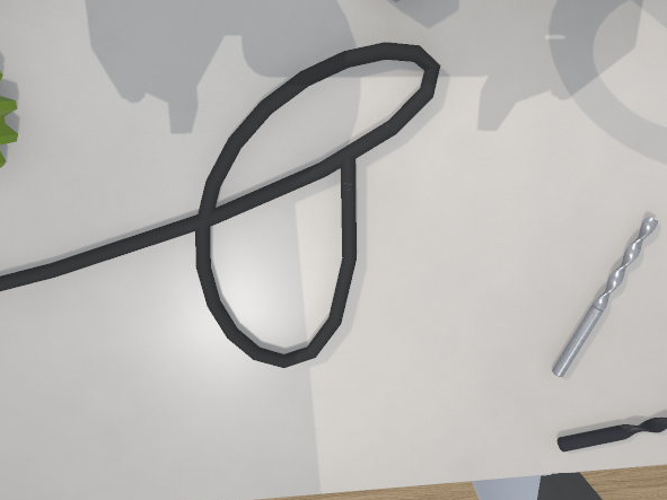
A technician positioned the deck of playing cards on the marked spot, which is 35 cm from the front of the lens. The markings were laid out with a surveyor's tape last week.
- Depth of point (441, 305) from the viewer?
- It's 20.4 cm away.
